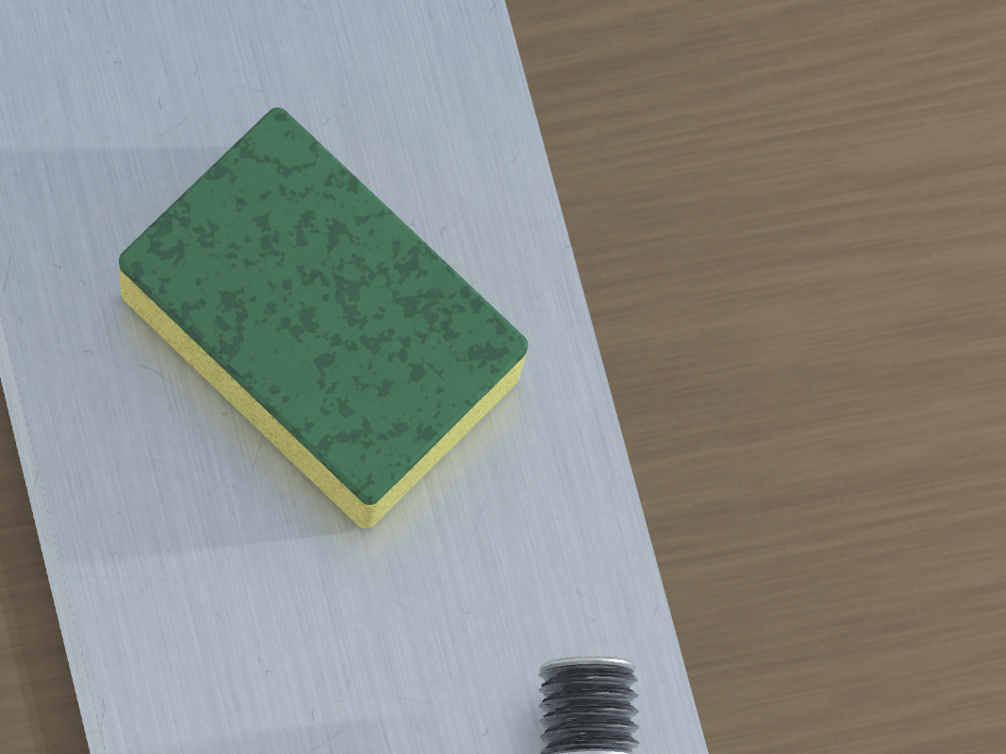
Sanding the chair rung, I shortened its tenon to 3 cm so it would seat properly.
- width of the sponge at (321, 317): 7 cm
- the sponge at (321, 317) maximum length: 10 cm
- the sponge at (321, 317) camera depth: 121 cm
